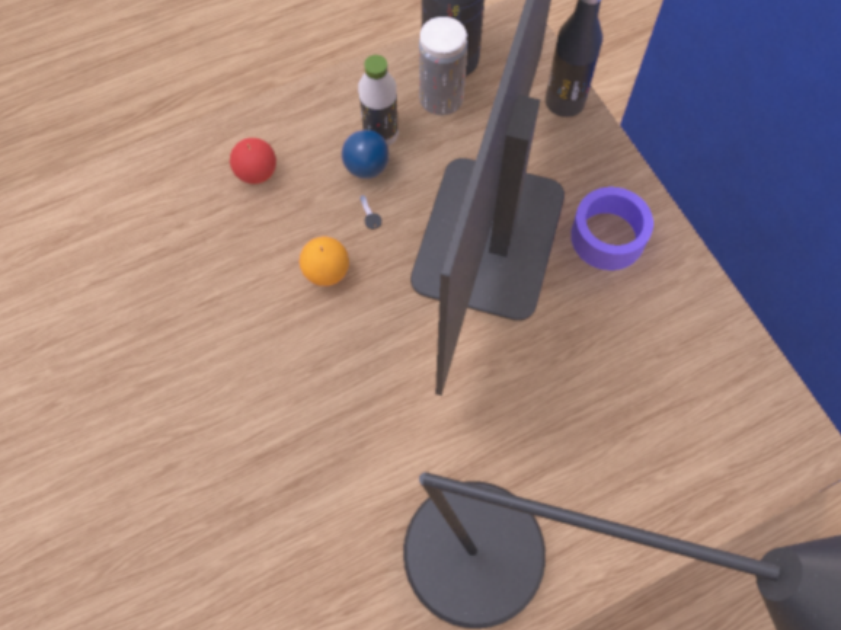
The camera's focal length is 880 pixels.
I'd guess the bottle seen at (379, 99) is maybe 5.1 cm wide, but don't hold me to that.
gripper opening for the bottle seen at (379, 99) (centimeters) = 4.8
